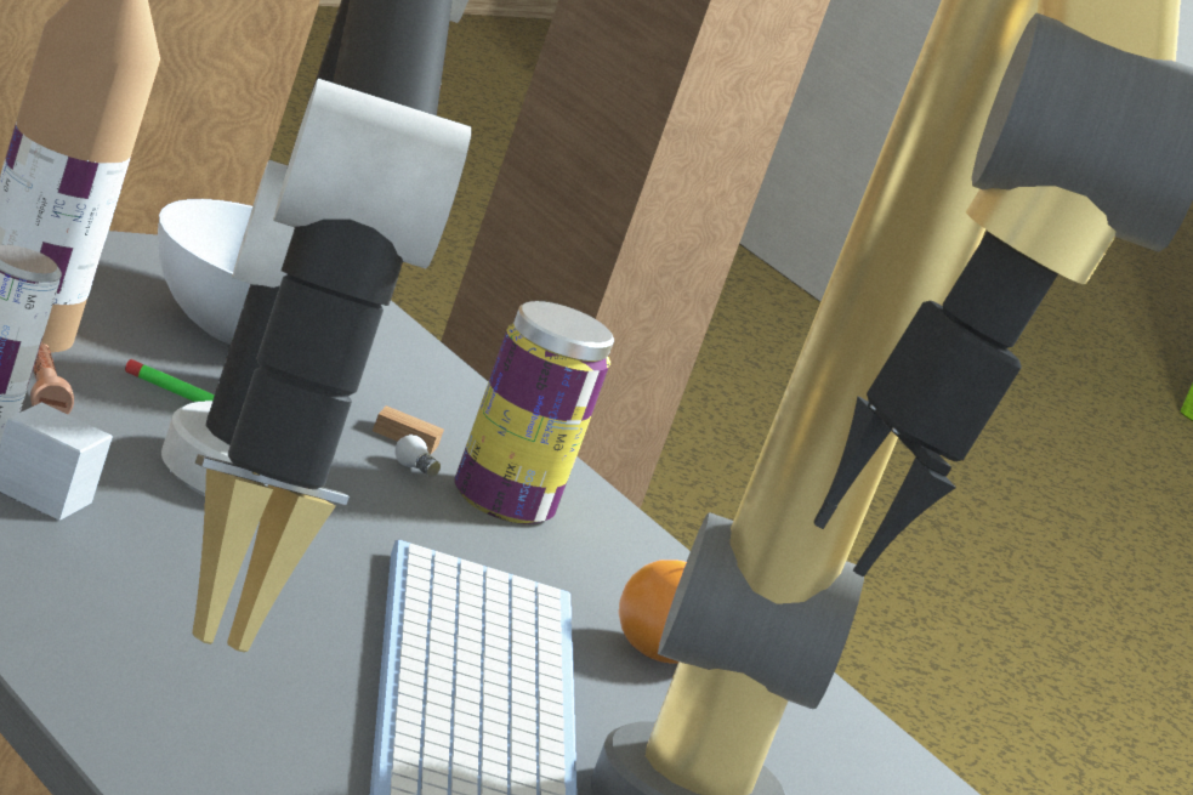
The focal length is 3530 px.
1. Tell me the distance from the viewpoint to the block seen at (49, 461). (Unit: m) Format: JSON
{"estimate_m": 2.36}
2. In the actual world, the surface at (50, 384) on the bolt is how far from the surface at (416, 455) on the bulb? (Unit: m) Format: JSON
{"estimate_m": 0.3}
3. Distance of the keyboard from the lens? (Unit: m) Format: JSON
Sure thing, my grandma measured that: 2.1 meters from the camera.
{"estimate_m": 2.1}
